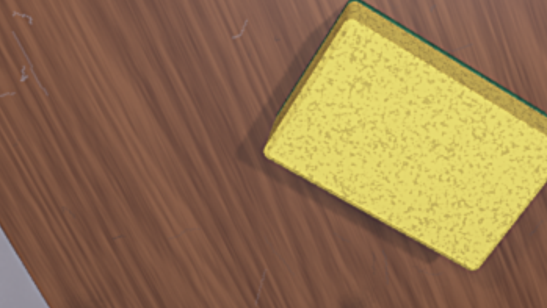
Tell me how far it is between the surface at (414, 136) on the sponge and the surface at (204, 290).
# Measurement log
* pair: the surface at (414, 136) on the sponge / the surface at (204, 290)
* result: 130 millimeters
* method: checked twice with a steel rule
130 millimeters
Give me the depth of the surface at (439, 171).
261 millimeters
